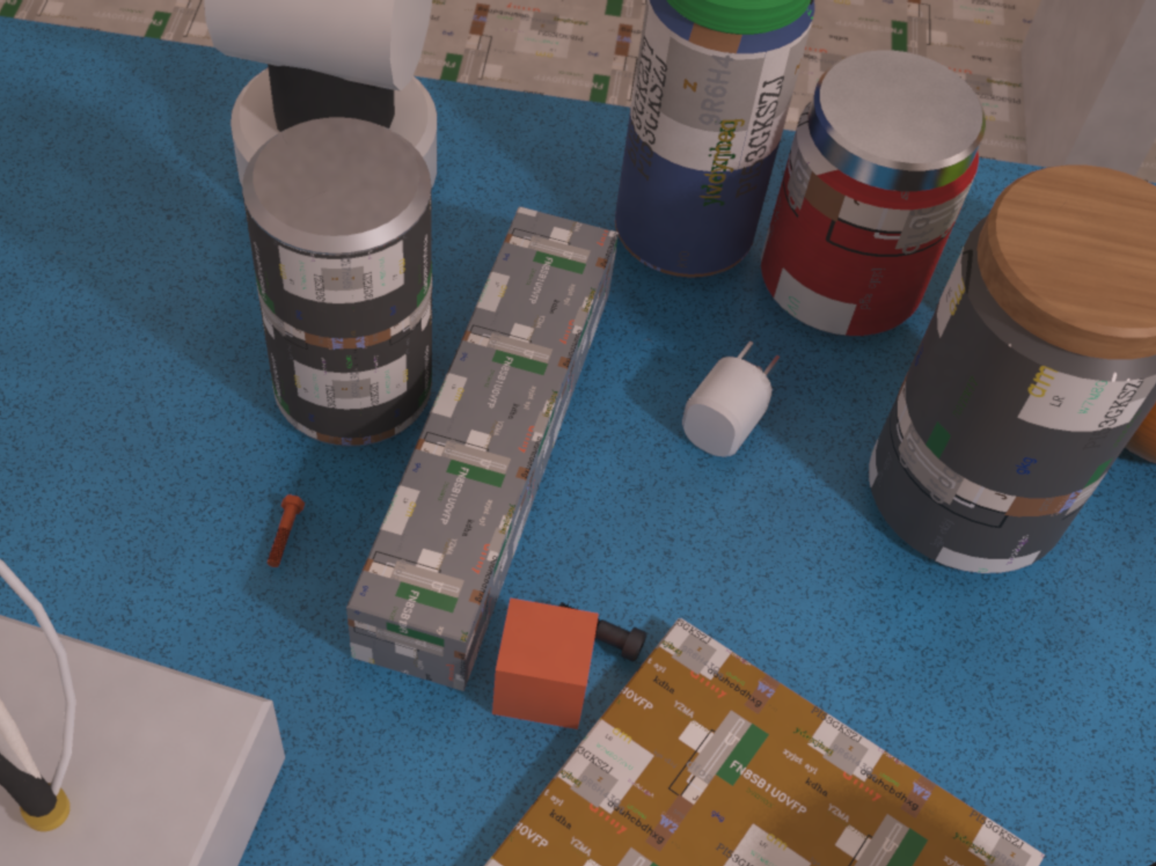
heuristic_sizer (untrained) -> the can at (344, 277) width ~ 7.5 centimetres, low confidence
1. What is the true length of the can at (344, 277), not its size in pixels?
13.1 centimetres
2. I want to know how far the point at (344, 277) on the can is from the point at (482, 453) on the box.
8.7 centimetres
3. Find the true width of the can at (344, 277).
6.4 centimetres
